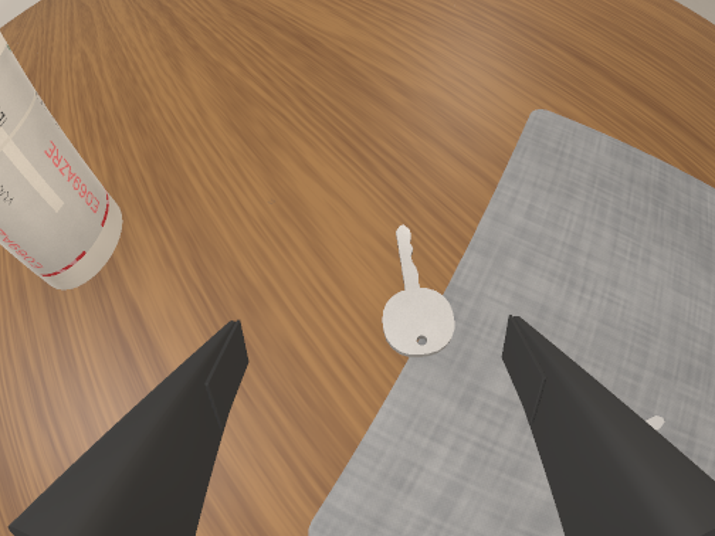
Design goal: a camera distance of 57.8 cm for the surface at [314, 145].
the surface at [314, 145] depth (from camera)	21.2 cm
